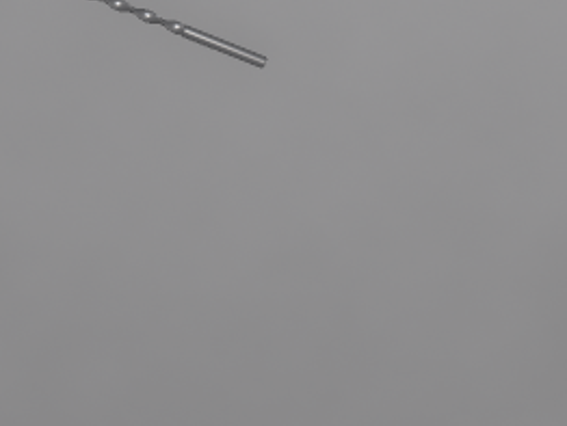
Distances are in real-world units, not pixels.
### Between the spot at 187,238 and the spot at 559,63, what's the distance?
10.4cm.

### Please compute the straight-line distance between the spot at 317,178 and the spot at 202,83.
4cm.

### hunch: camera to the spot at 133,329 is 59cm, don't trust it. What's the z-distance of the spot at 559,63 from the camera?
27.3cm.

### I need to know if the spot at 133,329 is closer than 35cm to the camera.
Yes.

